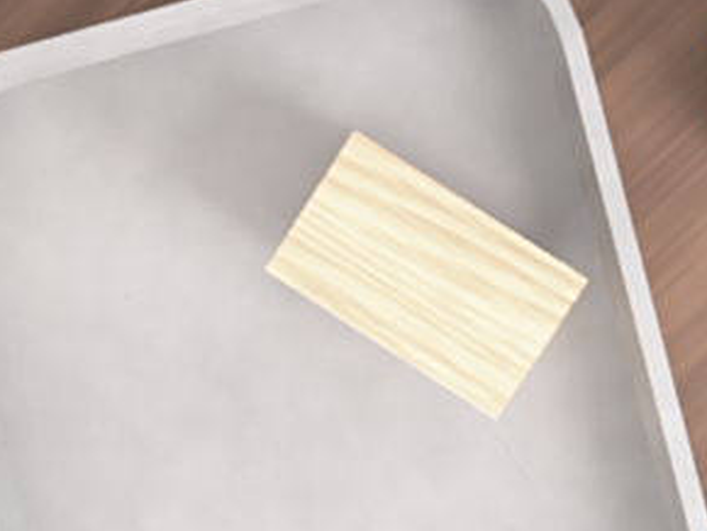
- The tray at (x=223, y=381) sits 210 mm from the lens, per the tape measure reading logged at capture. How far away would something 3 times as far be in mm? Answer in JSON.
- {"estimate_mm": 630}
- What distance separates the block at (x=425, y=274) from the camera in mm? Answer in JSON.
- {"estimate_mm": 179}
